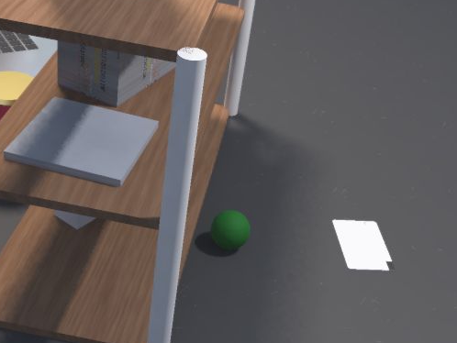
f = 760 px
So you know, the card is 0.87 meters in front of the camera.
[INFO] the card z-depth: 0.87 meters
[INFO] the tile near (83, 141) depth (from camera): 0.671 meters
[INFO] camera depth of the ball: 0.807 meters
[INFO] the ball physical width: 0.041 meters
